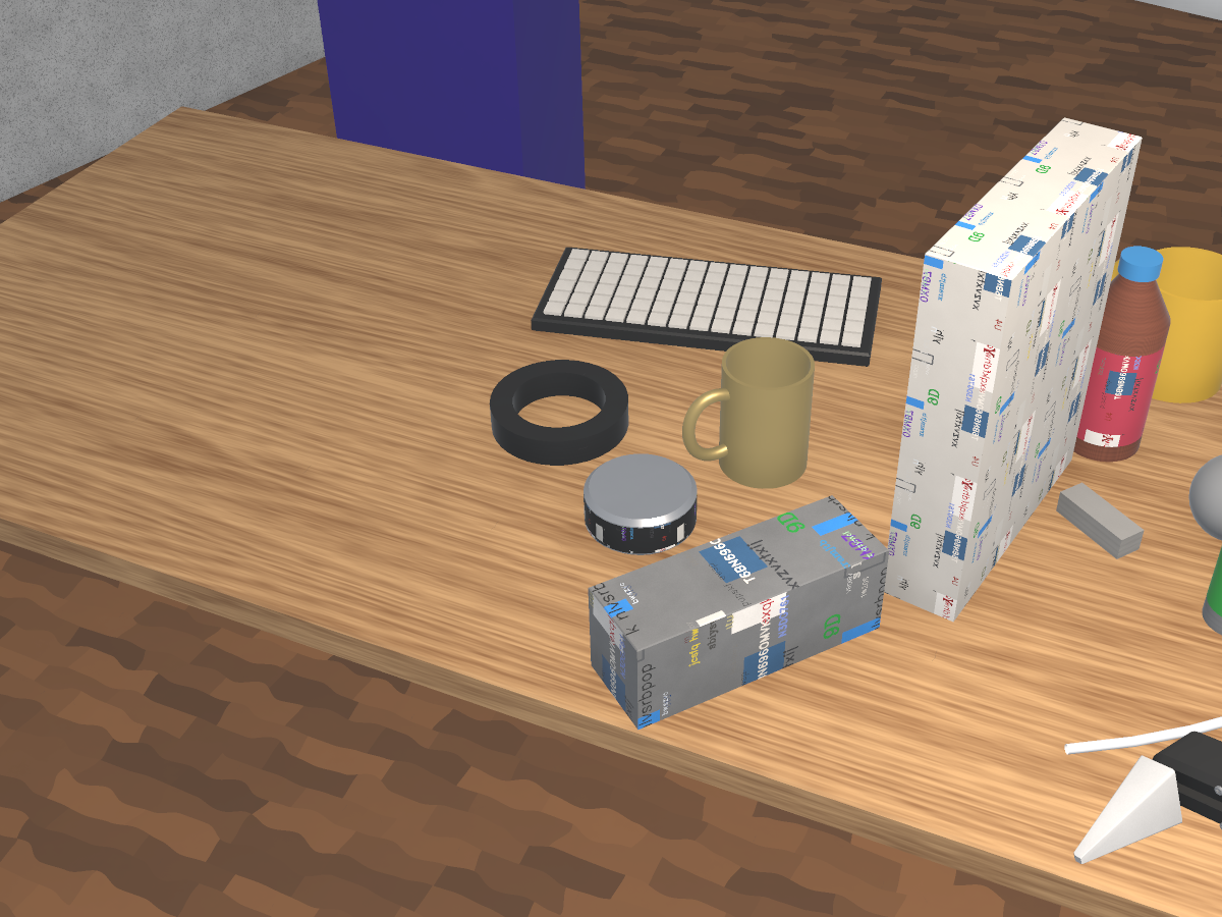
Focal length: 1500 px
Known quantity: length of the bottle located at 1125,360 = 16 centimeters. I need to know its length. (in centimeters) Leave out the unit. 16
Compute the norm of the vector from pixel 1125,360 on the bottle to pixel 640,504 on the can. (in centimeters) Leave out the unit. 35.1
